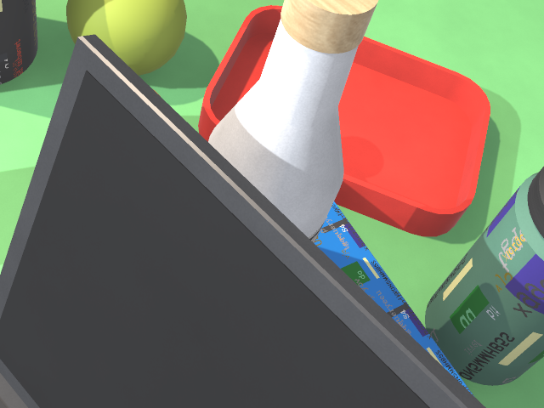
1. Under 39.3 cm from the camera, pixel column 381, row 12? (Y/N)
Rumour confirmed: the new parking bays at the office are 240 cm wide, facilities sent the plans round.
N.
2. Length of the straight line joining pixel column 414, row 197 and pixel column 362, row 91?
roughly 9.7 cm
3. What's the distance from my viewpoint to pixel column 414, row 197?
Looks like 50.3 cm.
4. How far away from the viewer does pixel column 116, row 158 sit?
It's roughly 27.2 cm from the lens.
